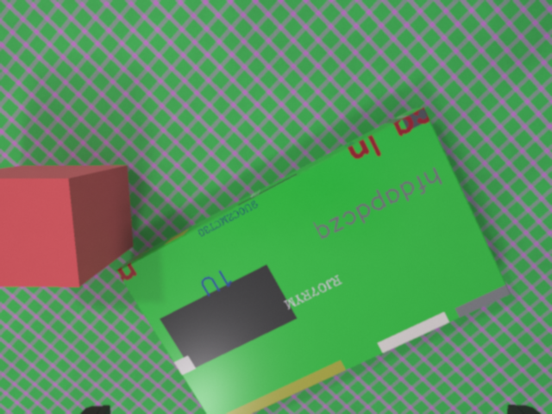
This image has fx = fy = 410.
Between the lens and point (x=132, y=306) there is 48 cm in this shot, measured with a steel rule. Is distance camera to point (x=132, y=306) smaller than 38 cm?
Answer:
No
